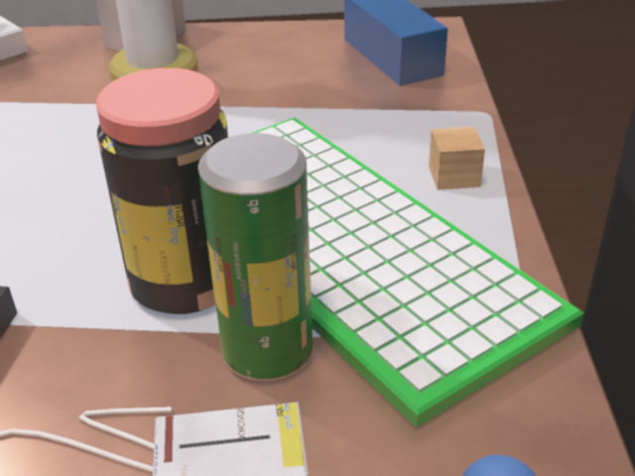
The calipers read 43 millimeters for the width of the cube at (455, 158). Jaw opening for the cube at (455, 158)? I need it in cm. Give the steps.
True size: about 4.3 cm (your figure)
No estimate is needed, so the answer is 4.3 cm.
